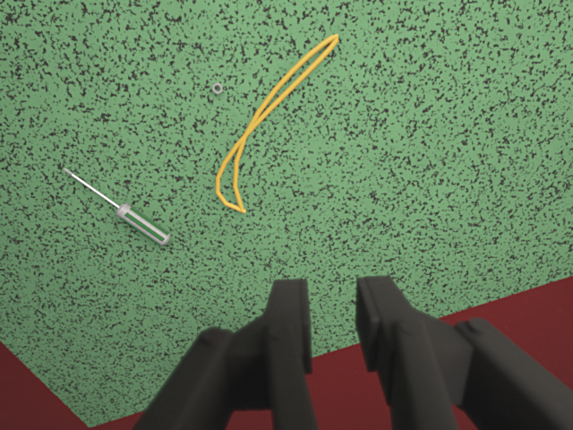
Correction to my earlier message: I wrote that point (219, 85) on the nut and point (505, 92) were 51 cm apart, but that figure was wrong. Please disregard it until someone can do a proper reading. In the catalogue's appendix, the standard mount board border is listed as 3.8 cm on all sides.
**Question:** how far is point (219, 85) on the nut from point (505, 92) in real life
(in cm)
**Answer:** My estimate is 29.8 cm.

